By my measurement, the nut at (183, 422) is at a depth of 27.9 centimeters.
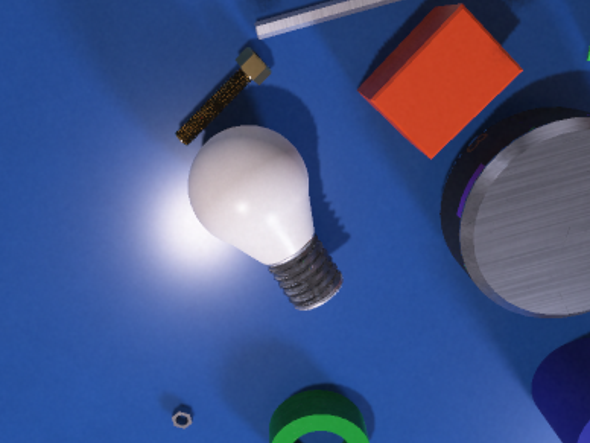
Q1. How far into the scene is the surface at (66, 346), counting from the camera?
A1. The camera is 26.4 centimeters from the surface at (66, 346).

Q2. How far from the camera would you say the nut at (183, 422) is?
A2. The camera is 27.9 centimeters from the nut at (183, 422).

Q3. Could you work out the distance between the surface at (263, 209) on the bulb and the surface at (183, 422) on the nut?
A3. 14.4 centimeters

